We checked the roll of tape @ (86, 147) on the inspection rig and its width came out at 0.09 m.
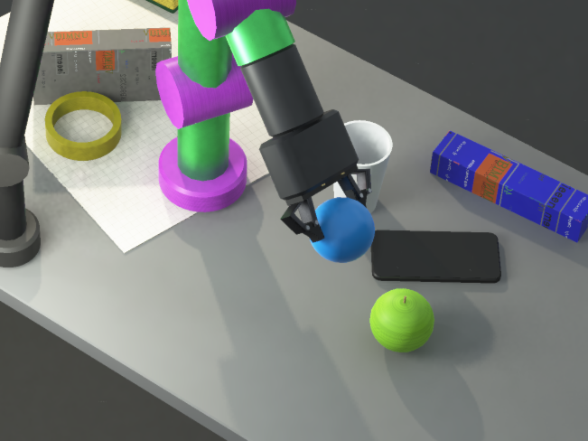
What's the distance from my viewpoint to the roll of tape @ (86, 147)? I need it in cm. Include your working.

Actual size = 9.0 cm, as given
Opposite edges: (45, 126), (121, 126)
Apparent size = 121 - 45 = 76 px
Focal length ≈ 2160 px
Distance from the camera = focal length · actual size / apparent size = 2160 · 9.0 / 76 = 255.8 cm
